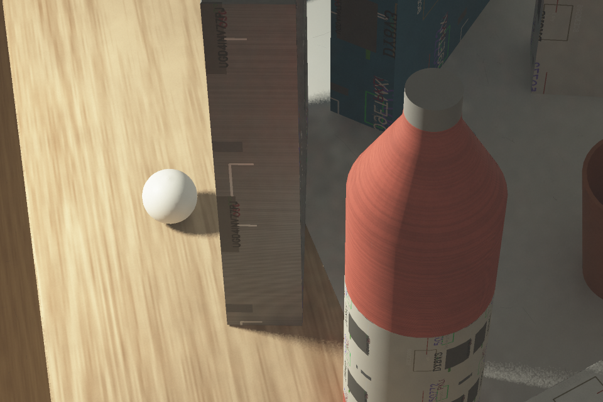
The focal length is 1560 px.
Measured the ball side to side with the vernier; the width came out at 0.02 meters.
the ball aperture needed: 0.02 meters.
